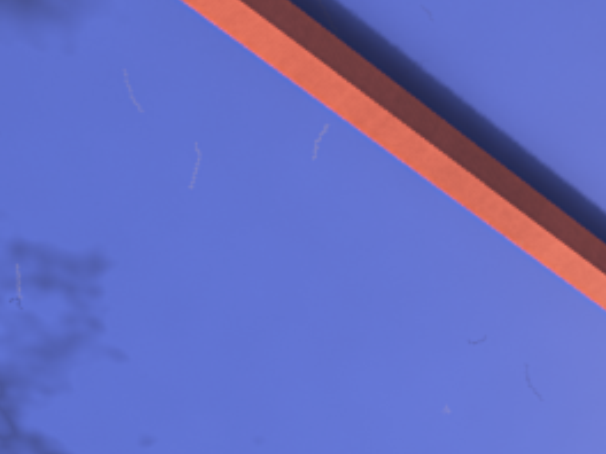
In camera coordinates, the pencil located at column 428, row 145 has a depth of 168 mm.
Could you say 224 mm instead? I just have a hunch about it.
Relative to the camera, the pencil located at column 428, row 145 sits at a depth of 168 mm.
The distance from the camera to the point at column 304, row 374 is 216 mm.
